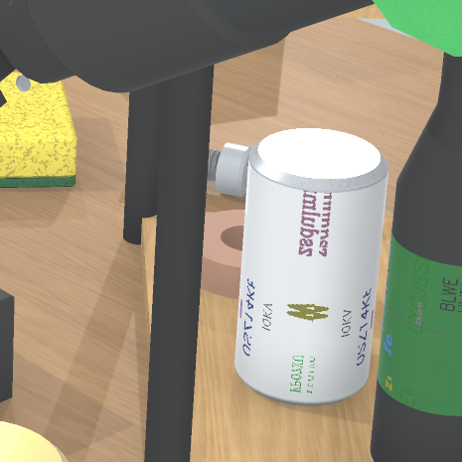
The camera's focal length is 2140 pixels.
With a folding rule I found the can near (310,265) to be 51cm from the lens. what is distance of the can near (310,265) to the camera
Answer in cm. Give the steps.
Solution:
Depth ≈ 51.0 cm, as given
There's nothing to calculate: the depth is 51.0 cm.
